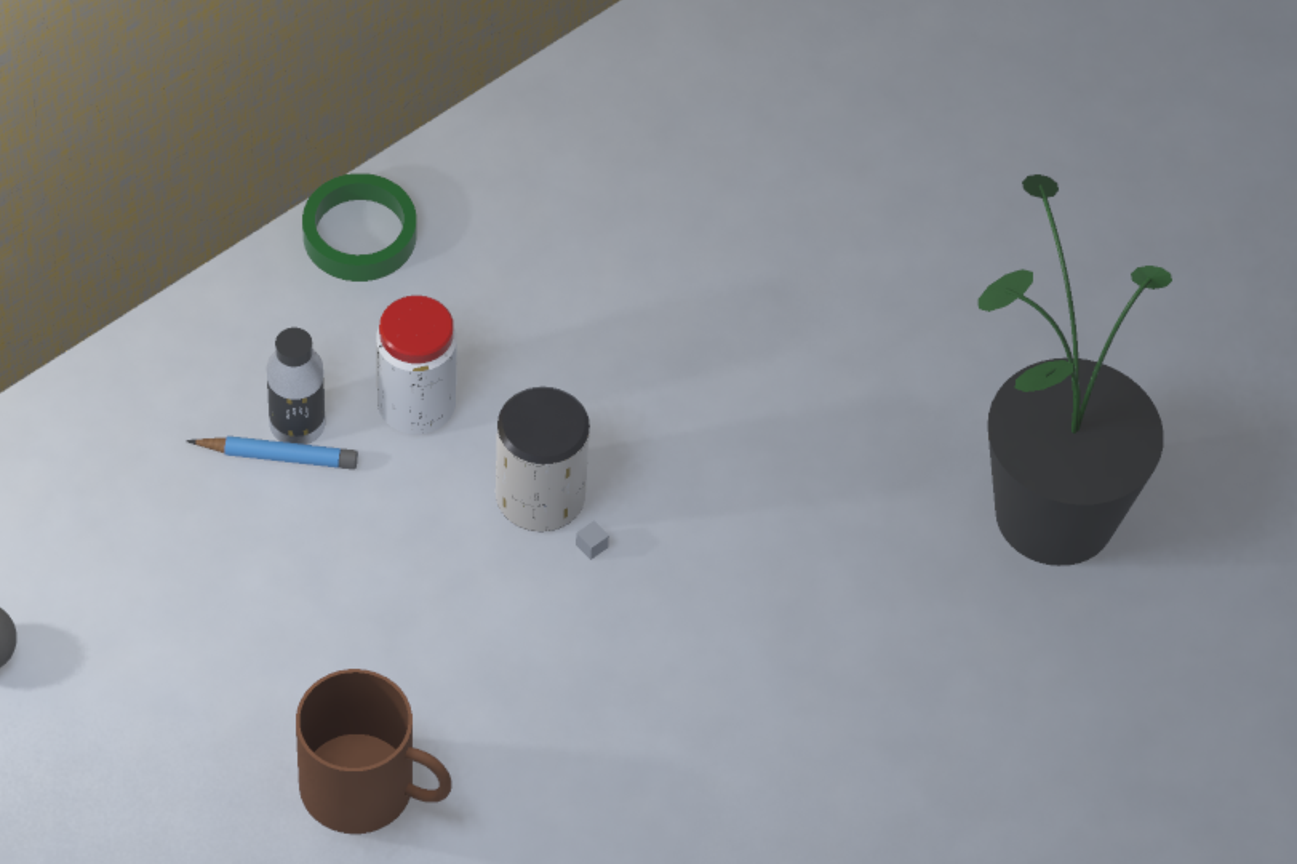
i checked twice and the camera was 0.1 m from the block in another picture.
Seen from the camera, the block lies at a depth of 3.23 m.
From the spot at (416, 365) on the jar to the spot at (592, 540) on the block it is 0.2 m.
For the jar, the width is 0.06 m.
